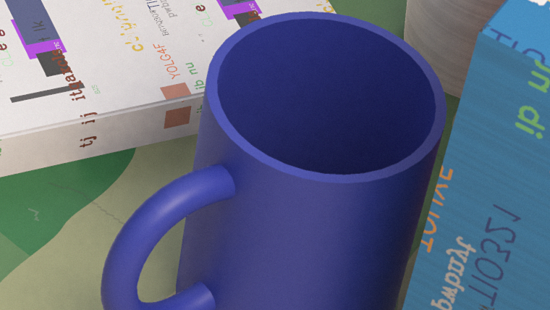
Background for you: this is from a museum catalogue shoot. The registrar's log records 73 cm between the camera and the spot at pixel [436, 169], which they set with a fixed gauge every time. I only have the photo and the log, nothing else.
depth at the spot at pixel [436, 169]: 73 cm.
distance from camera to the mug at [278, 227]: 59.9 cm.
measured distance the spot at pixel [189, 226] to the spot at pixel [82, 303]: 5.2 cm.
